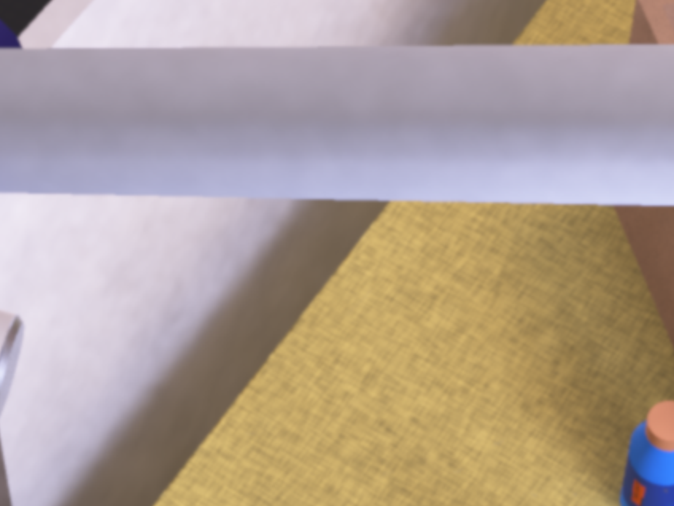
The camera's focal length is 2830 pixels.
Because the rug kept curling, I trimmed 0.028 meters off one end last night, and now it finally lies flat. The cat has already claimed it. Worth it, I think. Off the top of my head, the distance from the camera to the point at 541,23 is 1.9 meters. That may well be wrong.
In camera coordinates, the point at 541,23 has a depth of 2.1 meters.
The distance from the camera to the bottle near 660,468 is 1.8 meters.
